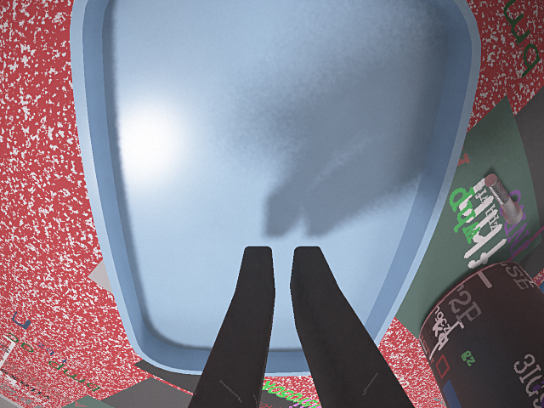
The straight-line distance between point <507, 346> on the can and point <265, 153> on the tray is 124 millimetres.
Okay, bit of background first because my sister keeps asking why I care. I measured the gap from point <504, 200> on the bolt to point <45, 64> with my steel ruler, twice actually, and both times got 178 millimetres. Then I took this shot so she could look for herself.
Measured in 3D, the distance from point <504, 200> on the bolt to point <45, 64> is 178 millimetres.
